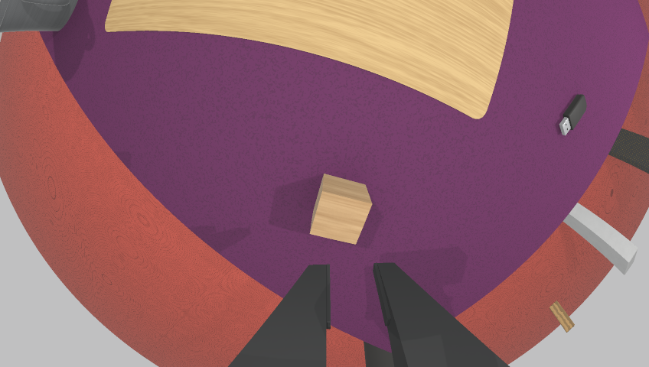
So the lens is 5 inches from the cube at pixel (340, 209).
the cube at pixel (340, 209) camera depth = 5 inches.
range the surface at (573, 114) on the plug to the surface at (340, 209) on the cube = 8.7 inches.
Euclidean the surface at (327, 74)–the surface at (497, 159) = 5.4 inches.
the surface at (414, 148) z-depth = 5.6 inches.
